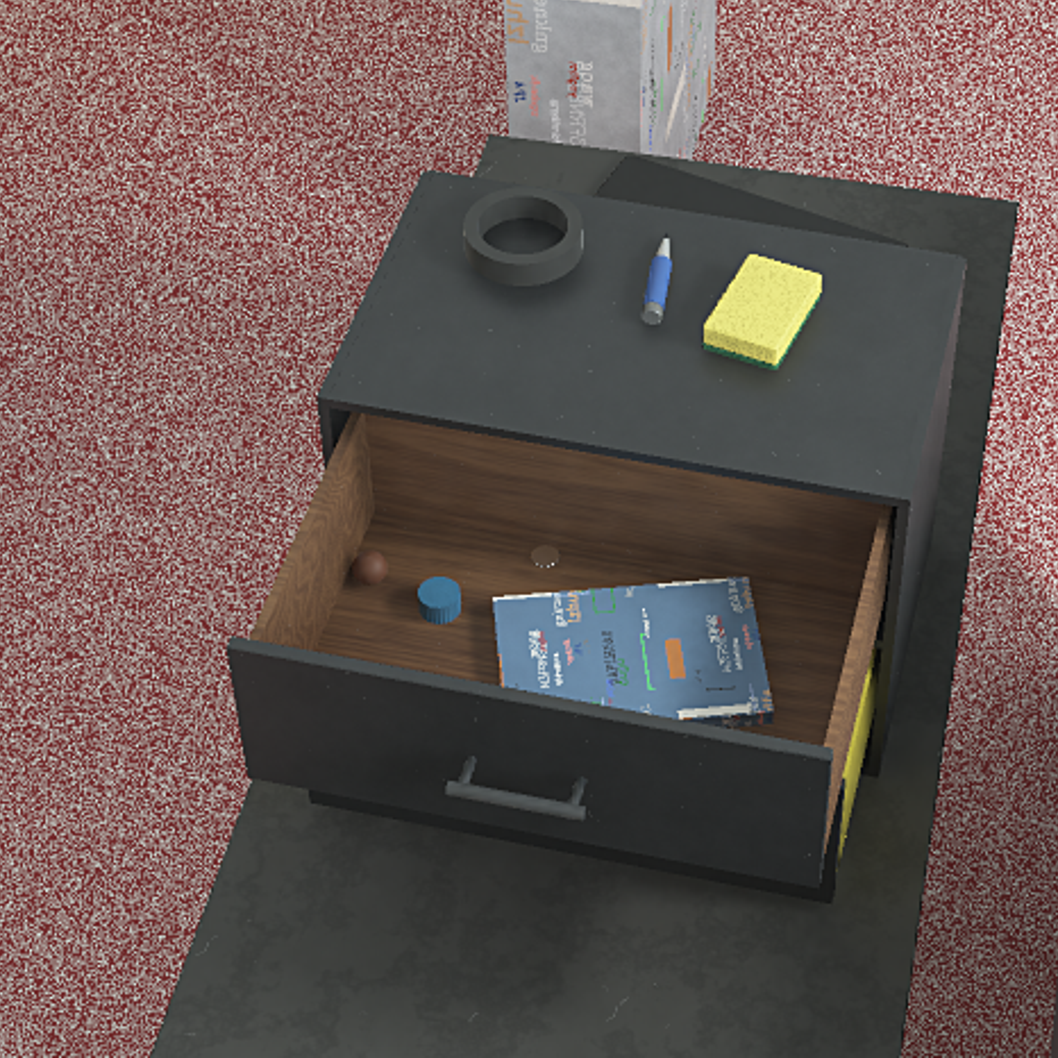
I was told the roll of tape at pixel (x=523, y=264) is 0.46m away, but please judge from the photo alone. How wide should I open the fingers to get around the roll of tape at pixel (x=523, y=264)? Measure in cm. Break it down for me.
Depth ≈ 221.2 cm
Edges: (464, 236), (582, 236)
Apparent size = 582 − 464 = 118 px
Focal length ≈ 2640 px
Physical size = depth × apparent size ÷ focal length = 221.2 × 118 ÷ 2640 = 9.9 cm
